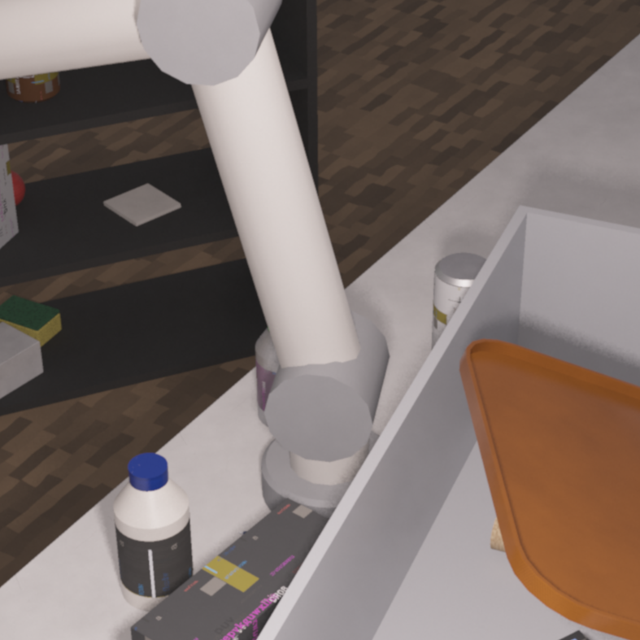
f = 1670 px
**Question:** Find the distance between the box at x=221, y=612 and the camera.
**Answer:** 117 cm

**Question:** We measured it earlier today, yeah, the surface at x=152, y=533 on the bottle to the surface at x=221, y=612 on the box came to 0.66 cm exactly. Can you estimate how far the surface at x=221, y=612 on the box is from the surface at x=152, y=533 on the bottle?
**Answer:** It looks closer to 11 cm, so I'd double-check that 0.66 cm.

